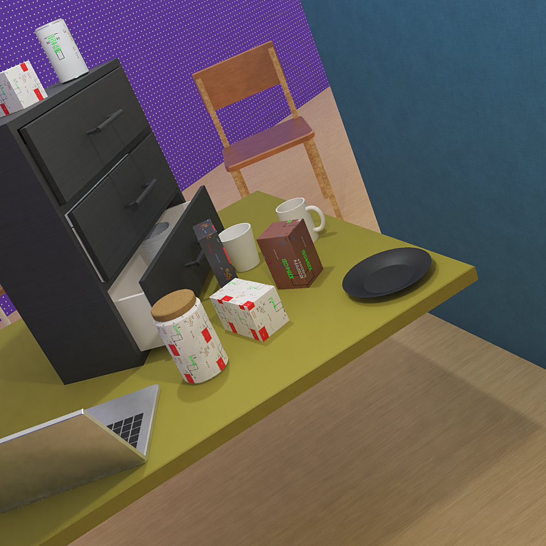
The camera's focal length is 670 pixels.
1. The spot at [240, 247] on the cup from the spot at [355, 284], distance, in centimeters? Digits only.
33.9
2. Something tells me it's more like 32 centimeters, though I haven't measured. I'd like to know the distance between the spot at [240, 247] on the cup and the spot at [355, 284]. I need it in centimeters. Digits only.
33.9
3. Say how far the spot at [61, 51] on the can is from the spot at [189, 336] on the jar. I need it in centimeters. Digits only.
70.7
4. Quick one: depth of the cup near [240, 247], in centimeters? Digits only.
150.1
